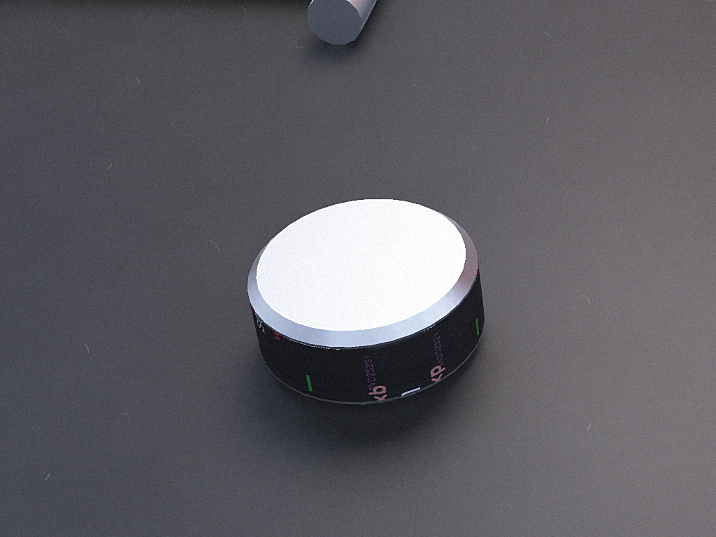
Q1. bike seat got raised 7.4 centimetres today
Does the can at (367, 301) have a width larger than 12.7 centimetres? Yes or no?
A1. No

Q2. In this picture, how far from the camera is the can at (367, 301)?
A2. Close to 63.9 centimetres.

